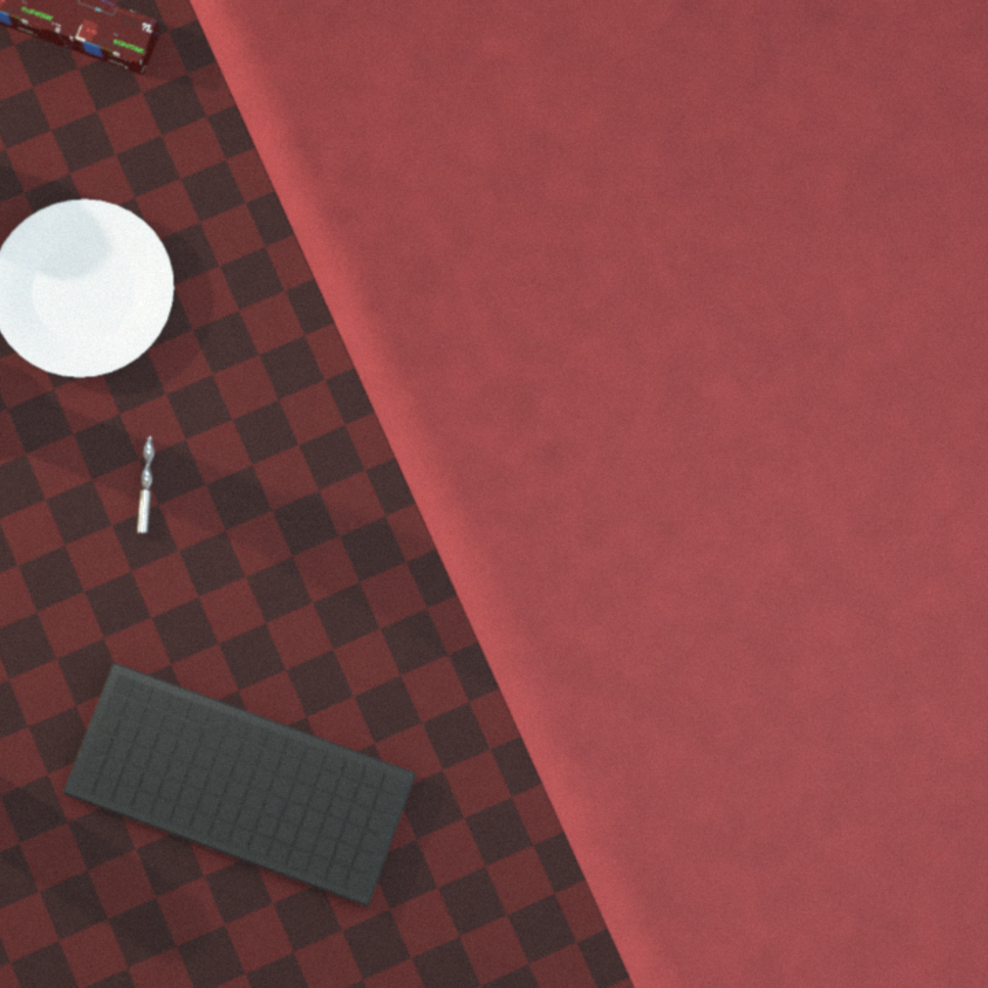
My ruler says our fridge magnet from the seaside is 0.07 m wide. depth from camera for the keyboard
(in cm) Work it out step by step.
True size ~ 12.8 cm
Opposite edges: (215, 849), (263, 718)
Size in pixels = sqrt((263 - 215)**2 + (849 - 718)**2) = 140 px
Focal length ~ 2320 px
Depth = focal length * true size / size in pixels = 2320 * 12.8 / 140 = 212.1 cm
